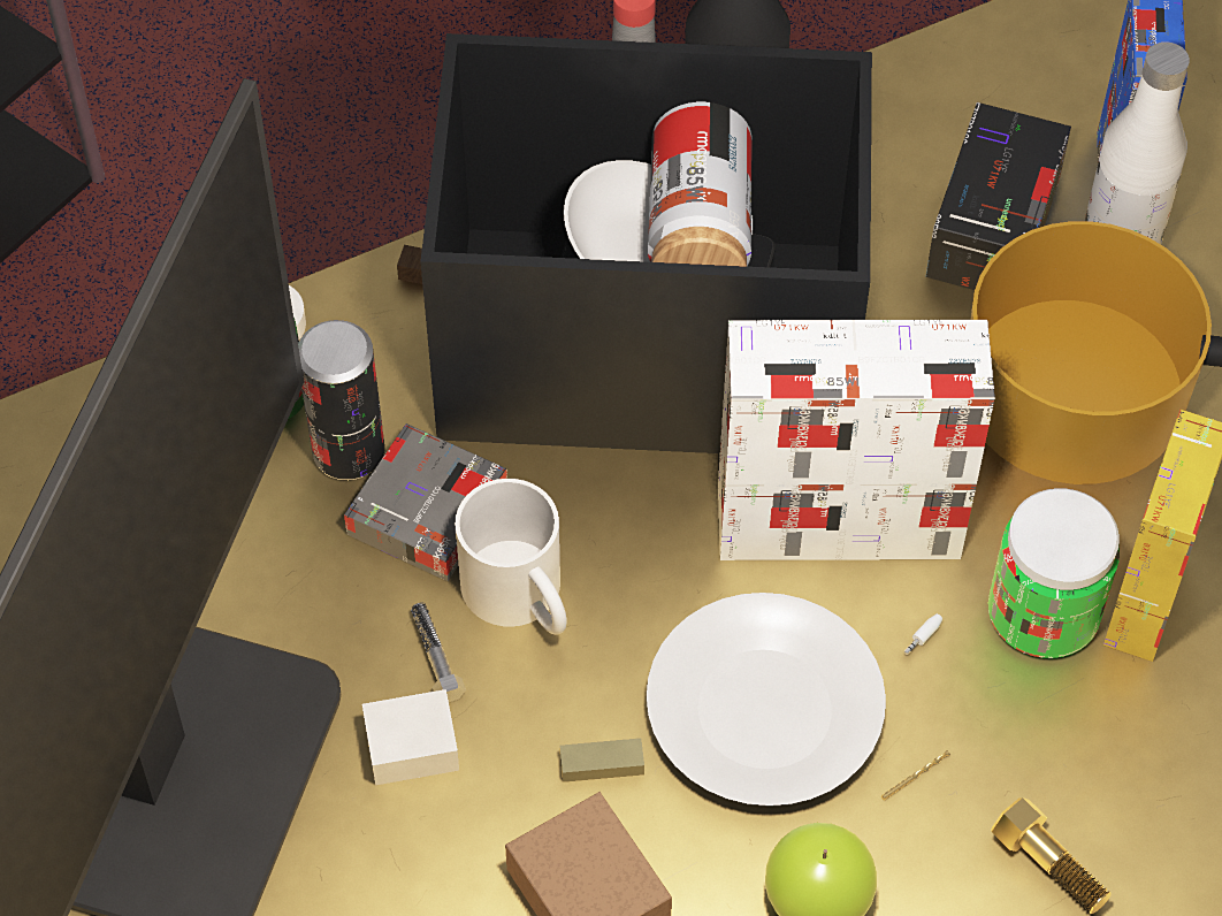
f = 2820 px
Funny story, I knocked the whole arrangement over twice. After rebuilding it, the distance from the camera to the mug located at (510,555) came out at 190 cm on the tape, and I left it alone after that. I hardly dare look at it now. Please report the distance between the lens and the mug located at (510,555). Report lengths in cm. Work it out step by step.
Distance from the camera = 190.0 cm (as stated)
Answer: 190.0 cm
